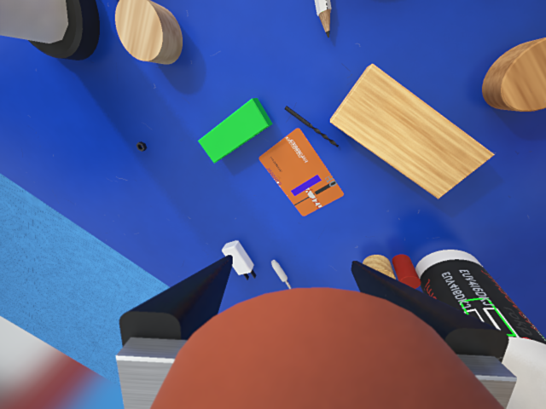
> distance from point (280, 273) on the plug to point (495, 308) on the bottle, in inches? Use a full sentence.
The 3D distance between point (280, 273) on the plug and point (495, 308) on the bottle comes to 8.1 in.
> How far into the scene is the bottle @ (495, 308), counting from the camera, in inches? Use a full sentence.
In camera coordinates, the bottle @ (495, 308) has a depth of 6.5 in.
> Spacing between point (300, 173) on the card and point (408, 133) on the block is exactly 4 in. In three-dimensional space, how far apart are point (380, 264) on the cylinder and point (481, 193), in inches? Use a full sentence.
The distance from point (380, 264) on the cylinder to point (481, 193) is 4.6 in.
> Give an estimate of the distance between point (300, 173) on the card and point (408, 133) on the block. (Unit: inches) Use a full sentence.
A string stretched from point (300, 173) on the card to point (408, 133) on the block would measure 4 in.
